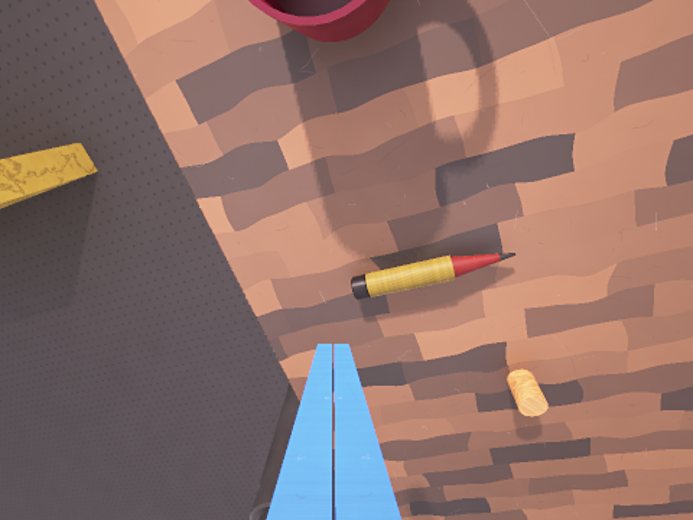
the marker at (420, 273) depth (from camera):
26 centimeters
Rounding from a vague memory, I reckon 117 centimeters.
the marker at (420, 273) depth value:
26 centimeters
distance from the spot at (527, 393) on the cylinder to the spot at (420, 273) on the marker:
14 centimeters
